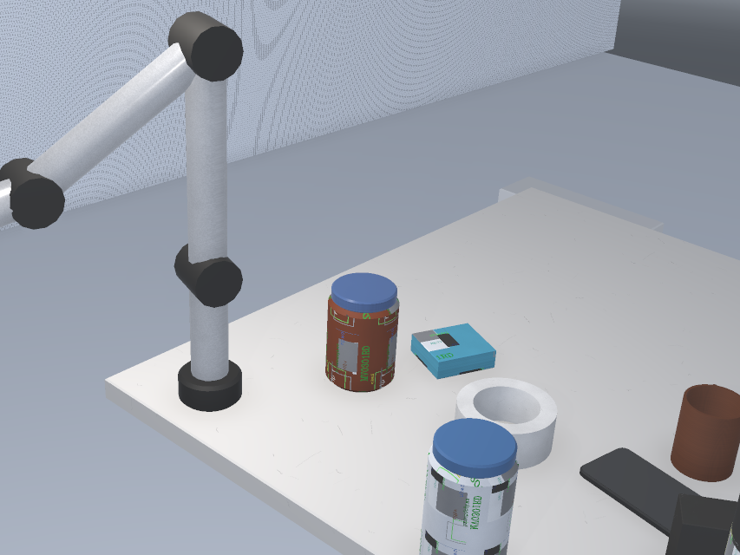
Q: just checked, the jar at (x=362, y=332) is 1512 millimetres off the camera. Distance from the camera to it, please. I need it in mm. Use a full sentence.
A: The range from the camera to the jar at (x=362, y=332) is 1512 millimetres.
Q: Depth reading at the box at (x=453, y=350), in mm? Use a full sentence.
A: The box at (x=453, y=350) sits 1619 millimetres from the camera.
